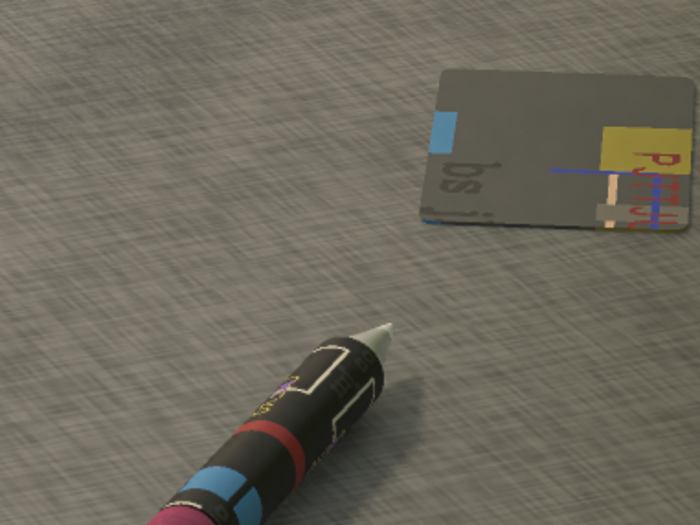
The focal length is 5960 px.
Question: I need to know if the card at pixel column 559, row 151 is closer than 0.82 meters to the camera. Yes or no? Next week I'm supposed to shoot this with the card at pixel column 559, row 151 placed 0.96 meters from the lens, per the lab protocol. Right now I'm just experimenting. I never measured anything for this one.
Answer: No.

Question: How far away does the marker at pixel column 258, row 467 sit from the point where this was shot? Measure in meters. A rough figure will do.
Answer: 1.05

